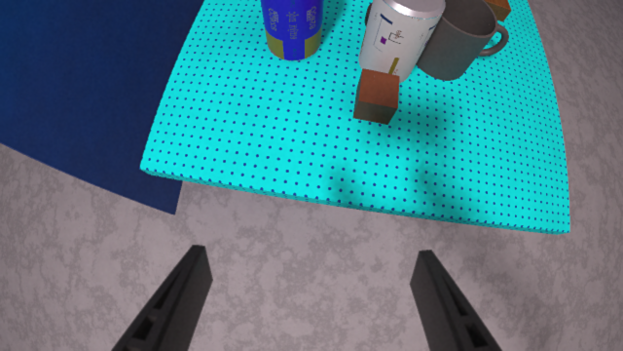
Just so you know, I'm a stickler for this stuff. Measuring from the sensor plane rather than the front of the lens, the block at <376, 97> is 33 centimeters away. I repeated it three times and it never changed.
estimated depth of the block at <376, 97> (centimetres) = 33
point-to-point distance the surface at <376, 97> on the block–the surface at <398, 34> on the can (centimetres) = 8
